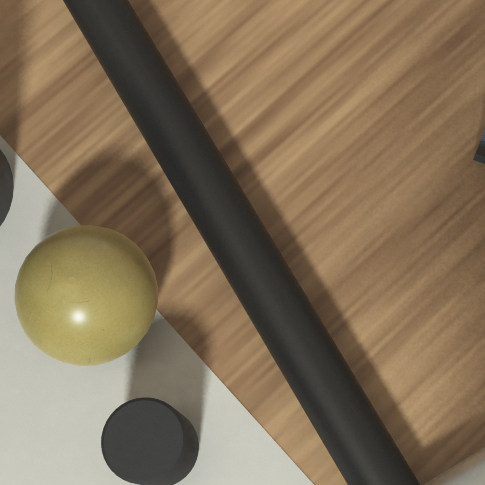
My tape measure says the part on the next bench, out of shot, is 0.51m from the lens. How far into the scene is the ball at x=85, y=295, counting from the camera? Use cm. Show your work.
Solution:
True size ≈ 5.5 cm
Edges: (14, 295), (157, 295)
Apparent size = 157 - 14 = 143 px
Focal length ≈ 1140 px
Distance from the camera = focal length × true size / apparent size = 1140 × 5.5 / 143 = 43.8 cm
